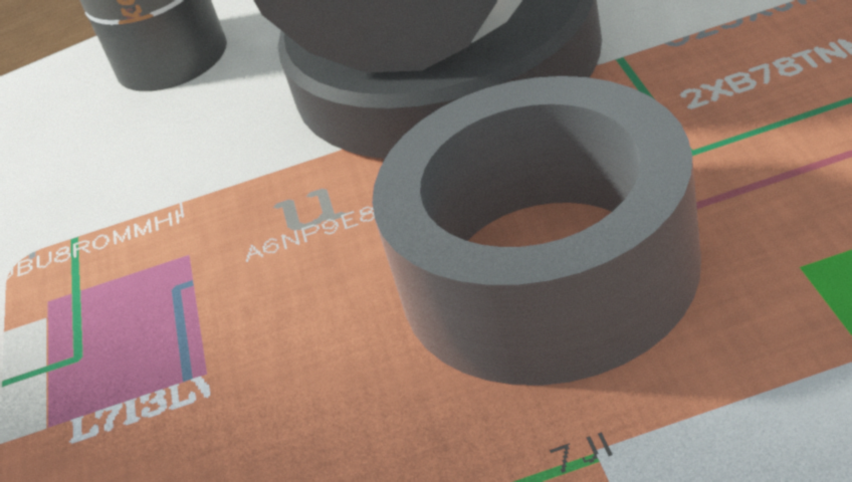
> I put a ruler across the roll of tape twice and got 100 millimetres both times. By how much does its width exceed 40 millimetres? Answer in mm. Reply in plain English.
That comes to 60 millimetres.
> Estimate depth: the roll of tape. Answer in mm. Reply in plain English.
The roll of tape has a depth from the camera of 356 millimetres.
